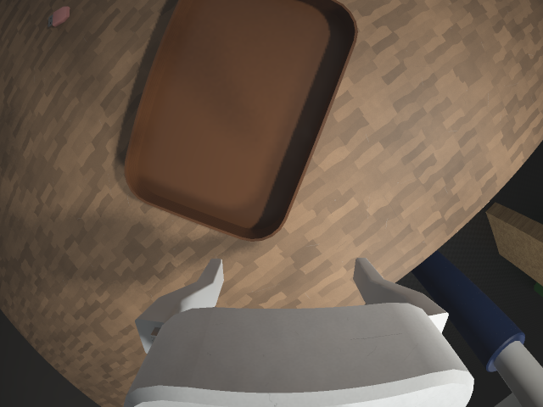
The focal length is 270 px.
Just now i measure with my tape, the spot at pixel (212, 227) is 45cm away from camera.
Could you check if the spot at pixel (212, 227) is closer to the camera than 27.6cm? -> Nope
